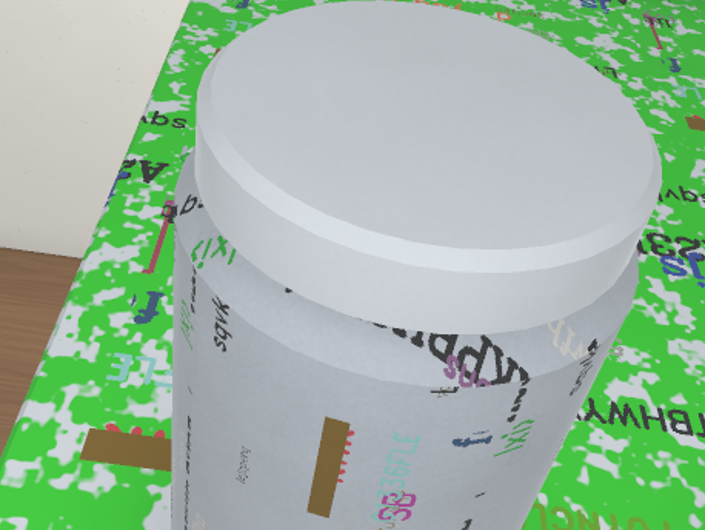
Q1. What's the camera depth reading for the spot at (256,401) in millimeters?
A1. 132

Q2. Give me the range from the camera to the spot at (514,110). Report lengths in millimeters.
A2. 136

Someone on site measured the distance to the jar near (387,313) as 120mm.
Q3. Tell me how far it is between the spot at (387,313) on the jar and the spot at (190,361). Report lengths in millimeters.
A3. 45

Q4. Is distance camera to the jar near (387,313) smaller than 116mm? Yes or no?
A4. No

